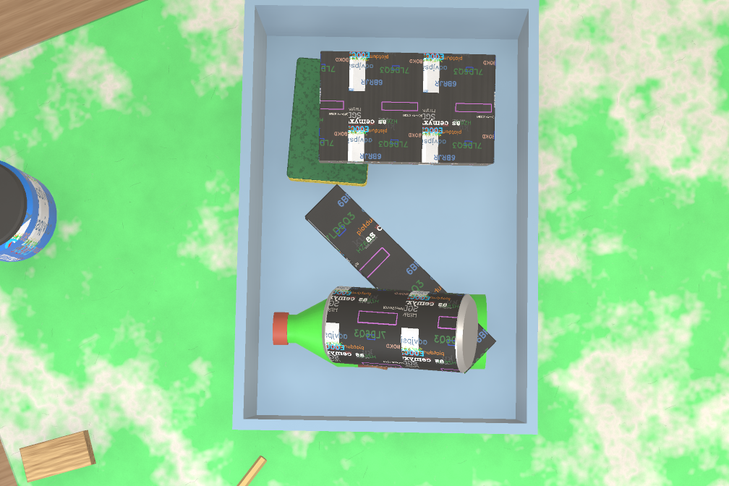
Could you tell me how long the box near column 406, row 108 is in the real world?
~15.6 cm
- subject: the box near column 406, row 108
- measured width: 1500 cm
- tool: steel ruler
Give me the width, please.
Roughly 10 cm. The 1500 cm figure must have the wrong number or unit.
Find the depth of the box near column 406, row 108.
~128 cm
